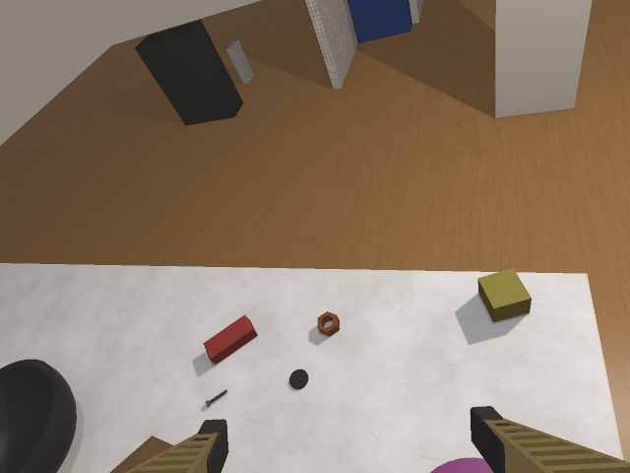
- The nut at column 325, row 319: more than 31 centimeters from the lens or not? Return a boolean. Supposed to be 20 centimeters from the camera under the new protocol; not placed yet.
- true
